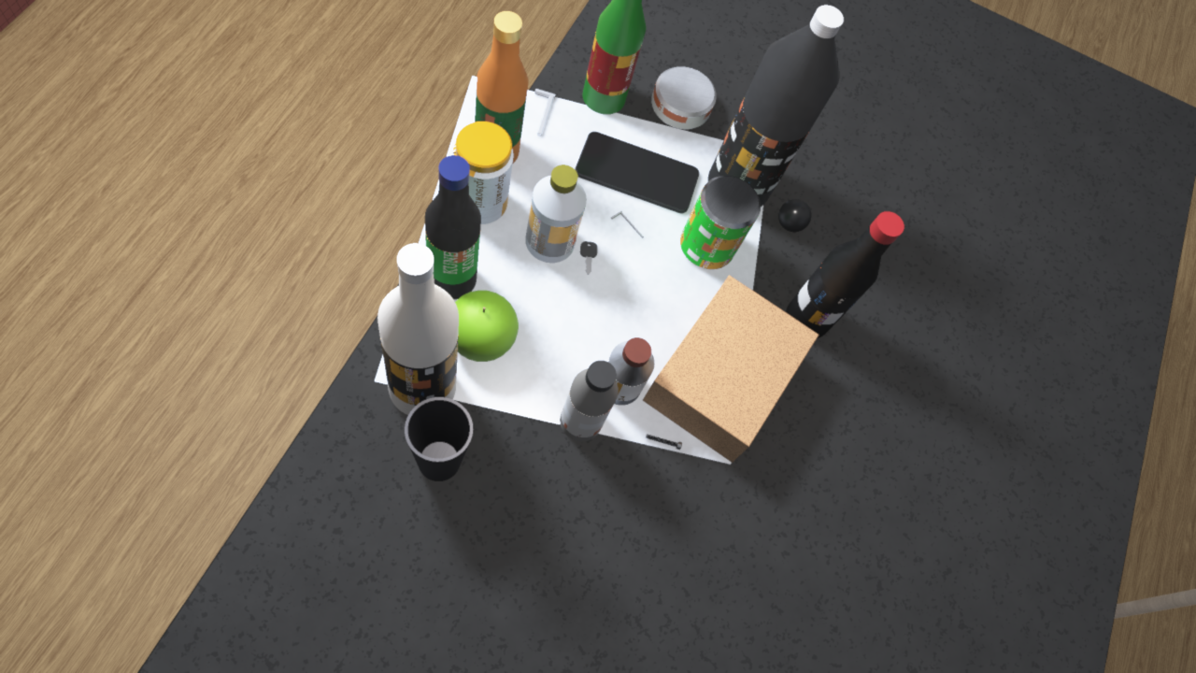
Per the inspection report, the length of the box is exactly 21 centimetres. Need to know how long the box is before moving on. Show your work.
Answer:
Real size ≈ 21.0 cm (as stated)
Answer: 21.0 cm
